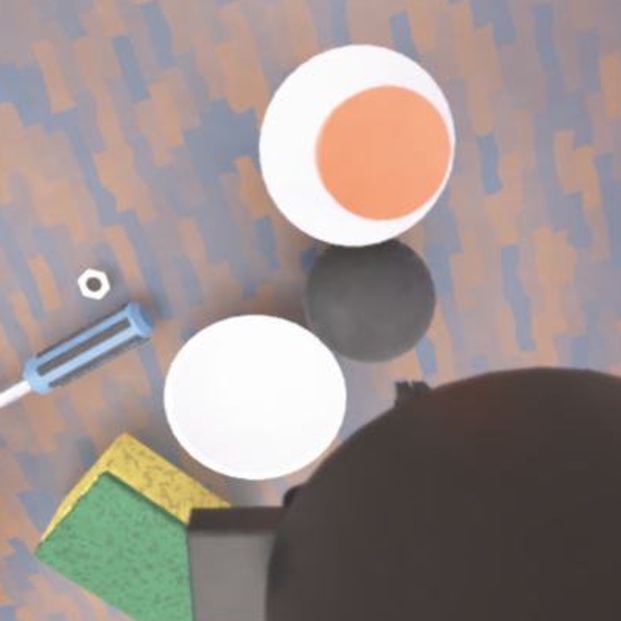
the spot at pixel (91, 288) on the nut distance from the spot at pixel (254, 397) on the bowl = 0.098 m
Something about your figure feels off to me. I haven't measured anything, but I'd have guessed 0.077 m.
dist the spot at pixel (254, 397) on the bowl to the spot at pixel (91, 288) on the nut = 0.098 m
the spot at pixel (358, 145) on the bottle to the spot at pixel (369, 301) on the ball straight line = 0.09 m
